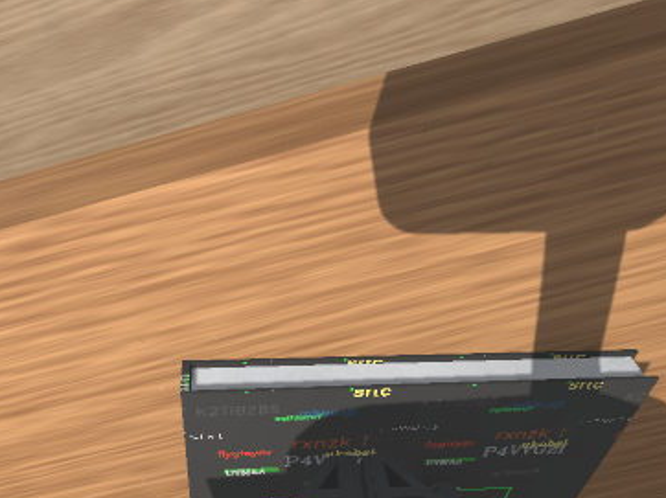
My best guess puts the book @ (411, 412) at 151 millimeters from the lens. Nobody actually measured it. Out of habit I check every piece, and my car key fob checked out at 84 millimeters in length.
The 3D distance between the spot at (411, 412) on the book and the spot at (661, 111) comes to 89 millimeters.
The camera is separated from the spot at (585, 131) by 123 millimeters.
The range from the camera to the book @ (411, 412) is 150 millimeters.
